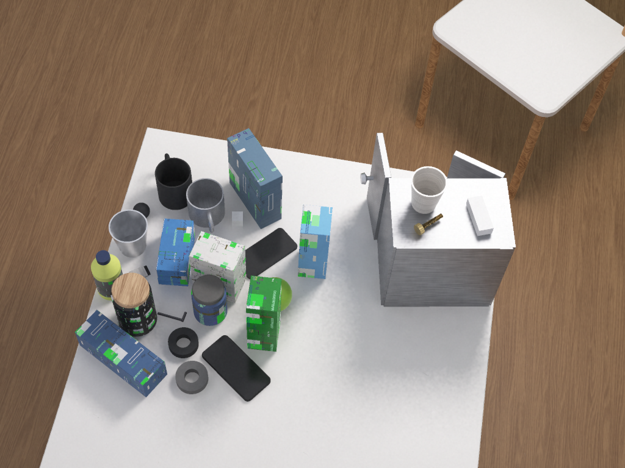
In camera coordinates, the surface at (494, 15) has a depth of 299cm.
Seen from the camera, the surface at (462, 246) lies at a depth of 212cm.
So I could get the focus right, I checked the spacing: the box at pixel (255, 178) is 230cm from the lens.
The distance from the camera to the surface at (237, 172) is 241cm.
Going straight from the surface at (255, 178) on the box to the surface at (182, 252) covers 24cm.
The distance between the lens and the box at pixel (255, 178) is 230cm.
